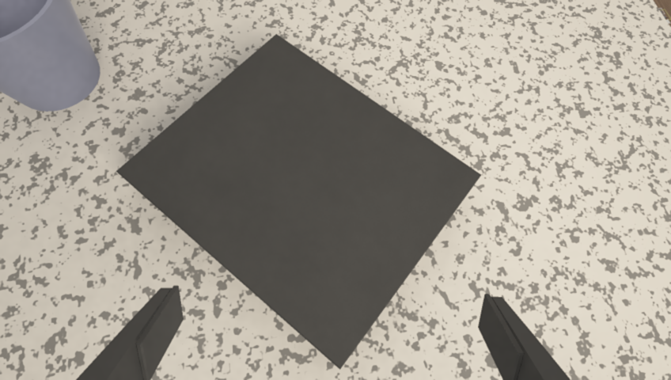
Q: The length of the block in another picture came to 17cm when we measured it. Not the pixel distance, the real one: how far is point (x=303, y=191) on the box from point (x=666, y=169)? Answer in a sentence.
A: The distance is about 28cm.
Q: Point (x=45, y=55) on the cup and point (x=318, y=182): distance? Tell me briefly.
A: Approximately 19cm.
